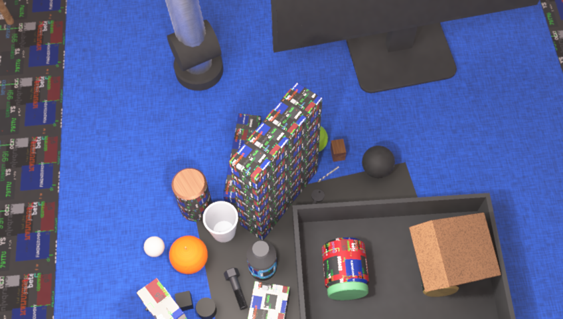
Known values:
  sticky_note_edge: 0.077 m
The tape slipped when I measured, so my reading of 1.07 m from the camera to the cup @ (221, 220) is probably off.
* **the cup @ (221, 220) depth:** 1.45 m
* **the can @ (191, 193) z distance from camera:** 1.35 m
